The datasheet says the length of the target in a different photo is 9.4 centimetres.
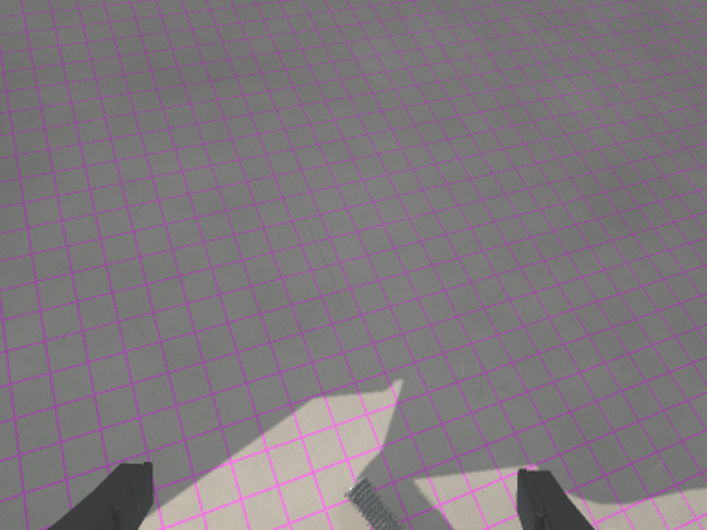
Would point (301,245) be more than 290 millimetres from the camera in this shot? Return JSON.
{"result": false}
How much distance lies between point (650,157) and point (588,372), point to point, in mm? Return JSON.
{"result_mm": 105}
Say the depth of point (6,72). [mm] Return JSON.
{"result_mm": 237}
